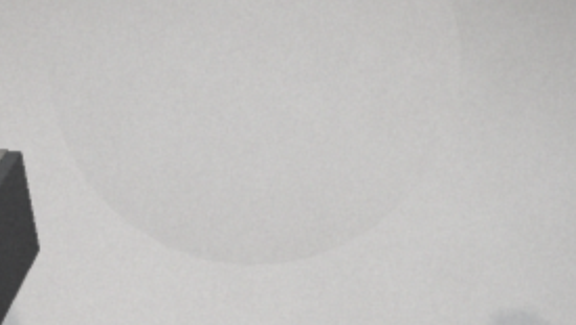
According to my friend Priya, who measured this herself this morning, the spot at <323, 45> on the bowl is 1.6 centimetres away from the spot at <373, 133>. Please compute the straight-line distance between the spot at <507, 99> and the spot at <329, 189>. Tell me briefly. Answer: 3.1 centimetres
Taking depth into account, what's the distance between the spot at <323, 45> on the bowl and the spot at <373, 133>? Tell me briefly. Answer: It's 1.6 centimetres.
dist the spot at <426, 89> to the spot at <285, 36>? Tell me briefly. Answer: It comes to 2.4 centimetres.
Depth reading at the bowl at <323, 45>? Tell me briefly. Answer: 13.8 centimetres from the camera.
